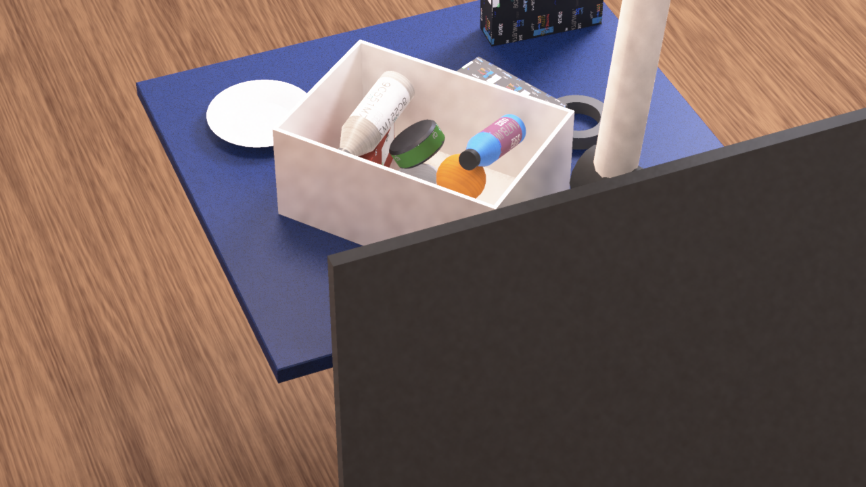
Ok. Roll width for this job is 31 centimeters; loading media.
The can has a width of 8 centimeters.
